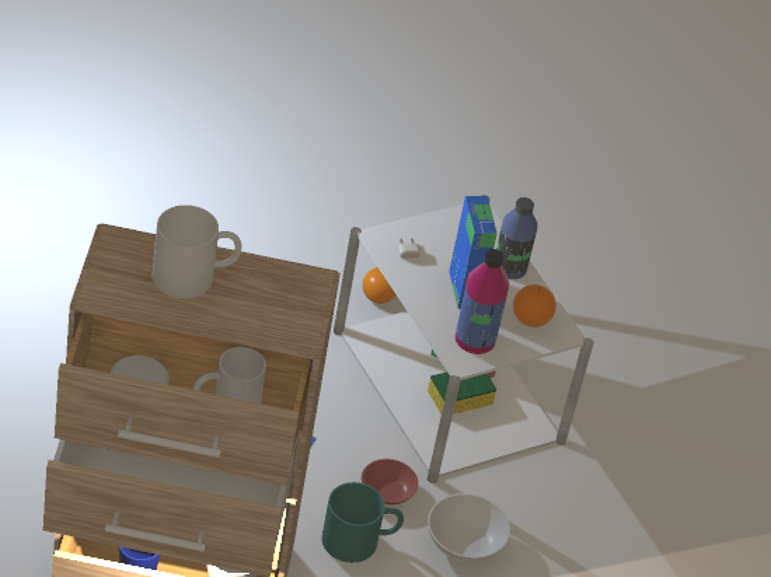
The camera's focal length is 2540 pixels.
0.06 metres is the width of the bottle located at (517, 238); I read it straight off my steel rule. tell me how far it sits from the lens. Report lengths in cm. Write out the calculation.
Physical size ≈ 6.0 cm (from the question)
Endpoints: (499, 234), (533, 242)
Size in the image = √((533 - 499)² + (242 - 234)²) = 35 px
Distance from the camera = focal length · physical size / size in the image = 2540 · 6.0 / 35 = 435.4 cm
